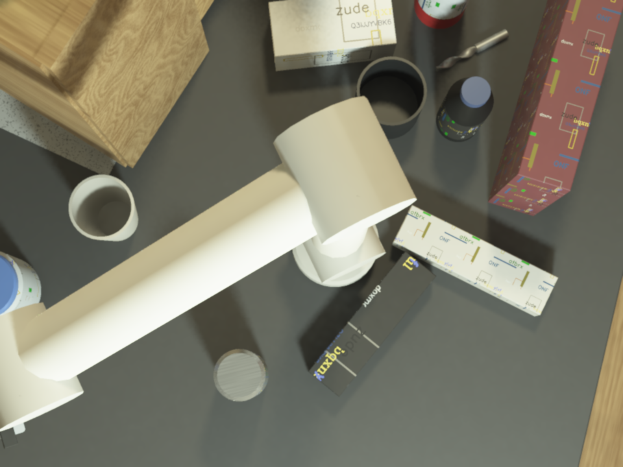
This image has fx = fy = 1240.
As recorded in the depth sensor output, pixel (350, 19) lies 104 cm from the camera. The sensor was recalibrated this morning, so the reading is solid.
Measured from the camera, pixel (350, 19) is 104 cm away.
